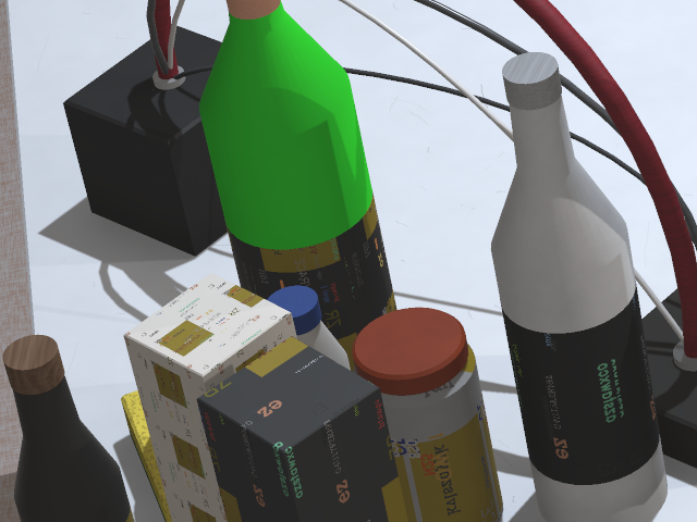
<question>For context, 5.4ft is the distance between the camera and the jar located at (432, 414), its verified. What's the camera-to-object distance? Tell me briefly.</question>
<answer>Based on your figure, 5.4ft.</answer>
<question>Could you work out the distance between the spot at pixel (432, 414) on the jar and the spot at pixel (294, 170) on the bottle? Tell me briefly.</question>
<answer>0.4ft</answer>
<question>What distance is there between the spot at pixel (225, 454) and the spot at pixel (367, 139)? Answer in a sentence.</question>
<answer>I get 1.4ft.</answer>
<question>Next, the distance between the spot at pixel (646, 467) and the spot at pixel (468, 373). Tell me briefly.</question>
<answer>0.3ft</answer>
